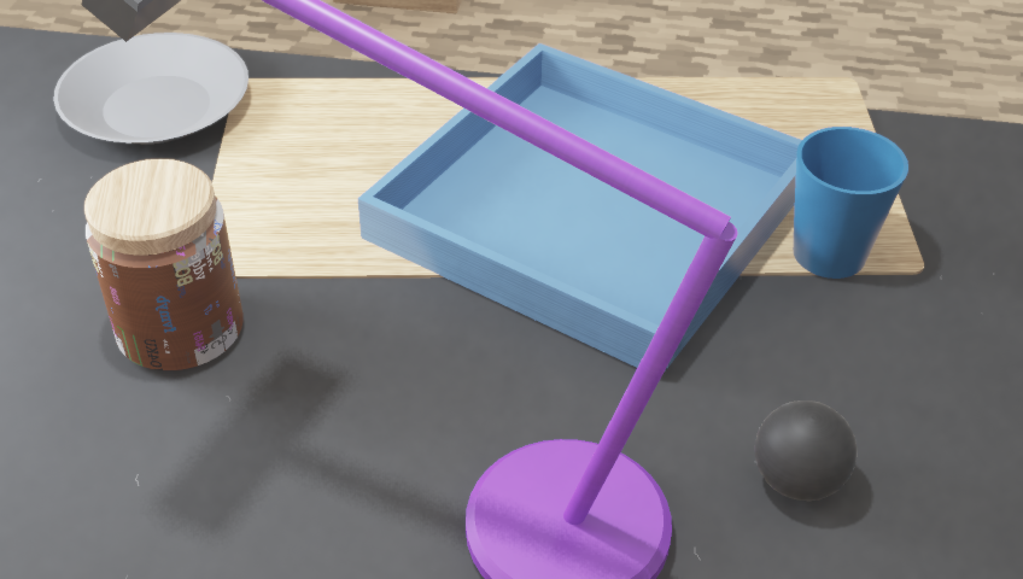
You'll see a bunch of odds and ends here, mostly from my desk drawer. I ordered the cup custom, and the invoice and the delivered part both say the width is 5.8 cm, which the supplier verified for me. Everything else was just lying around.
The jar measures 7.4 cm across.
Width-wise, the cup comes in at 5.8 cm.
